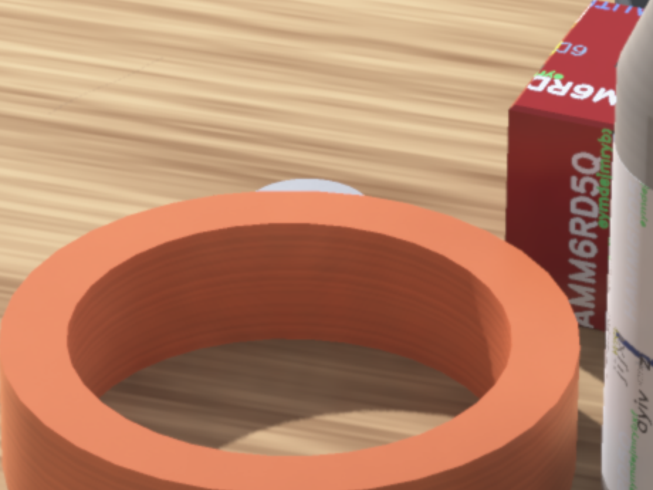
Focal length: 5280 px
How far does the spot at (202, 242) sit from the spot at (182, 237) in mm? ~4 mm
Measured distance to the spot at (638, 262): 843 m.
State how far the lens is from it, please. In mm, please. Roughly 843 mm. The 843 m figure must have the wrong number or unit.
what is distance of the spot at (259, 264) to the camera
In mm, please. ~935 mm
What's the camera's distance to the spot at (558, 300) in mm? ~909 mm
